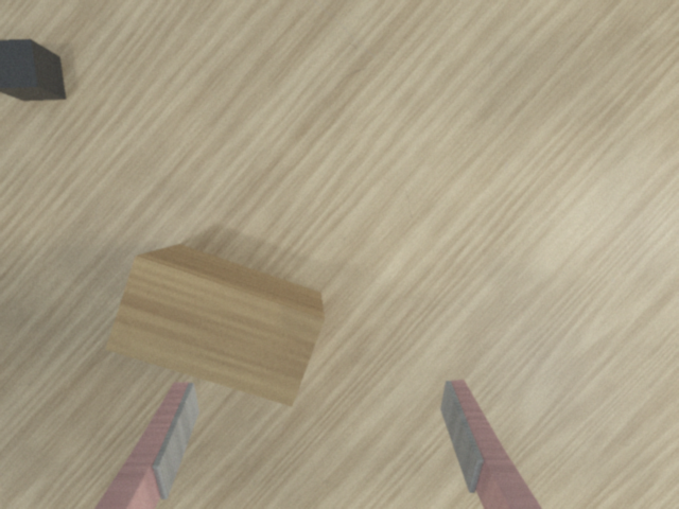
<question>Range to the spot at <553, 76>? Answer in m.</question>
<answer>Relative to the camera, the spot at <553, 76> sits at a depth of 0.209 m.</answer>
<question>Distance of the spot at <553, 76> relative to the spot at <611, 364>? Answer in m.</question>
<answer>The 3D distance between the spot at <611, 364> and the spot at <553, 76> comes to 0.172 m.</answer>
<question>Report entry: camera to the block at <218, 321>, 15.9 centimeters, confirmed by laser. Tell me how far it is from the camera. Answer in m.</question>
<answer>The camera is separated from the block at <218, 321> by 0.159 m.</answer>
